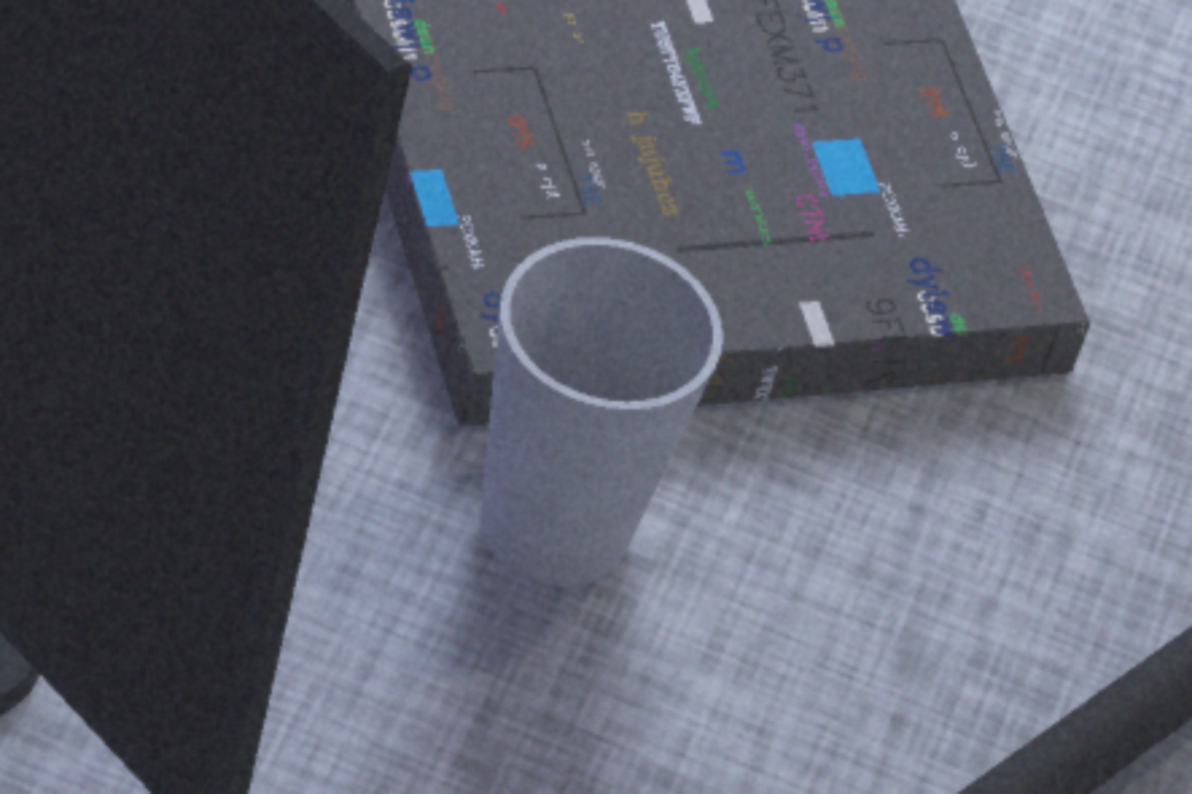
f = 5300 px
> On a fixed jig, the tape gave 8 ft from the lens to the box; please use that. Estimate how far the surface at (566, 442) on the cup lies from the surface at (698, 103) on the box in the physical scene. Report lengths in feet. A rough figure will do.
1 ft
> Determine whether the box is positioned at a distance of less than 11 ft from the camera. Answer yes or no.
yes
